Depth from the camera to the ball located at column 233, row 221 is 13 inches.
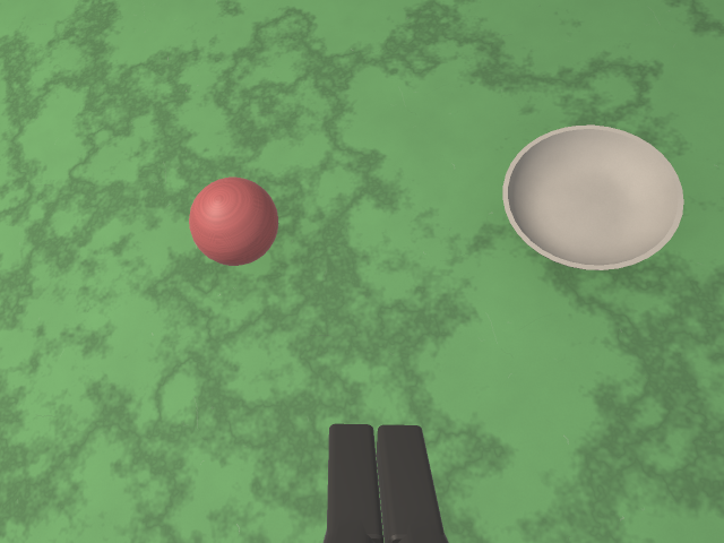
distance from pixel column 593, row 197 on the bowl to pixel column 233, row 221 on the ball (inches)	8.5
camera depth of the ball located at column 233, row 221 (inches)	13
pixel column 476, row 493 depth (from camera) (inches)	11.9
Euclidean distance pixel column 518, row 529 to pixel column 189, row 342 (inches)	8.5
